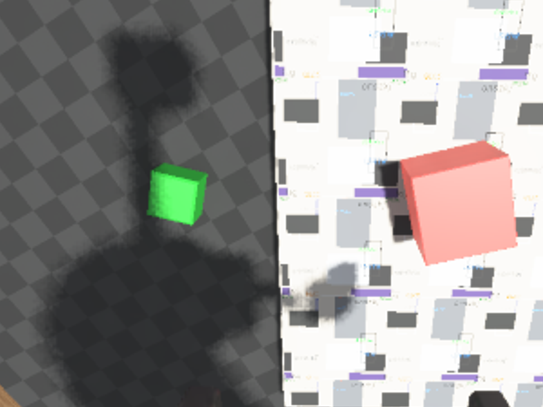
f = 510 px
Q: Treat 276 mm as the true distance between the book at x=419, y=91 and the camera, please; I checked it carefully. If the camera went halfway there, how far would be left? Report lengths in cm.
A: 13.8 centimeters.
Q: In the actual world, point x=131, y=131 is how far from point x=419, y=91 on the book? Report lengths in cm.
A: 16.7 centimeters.
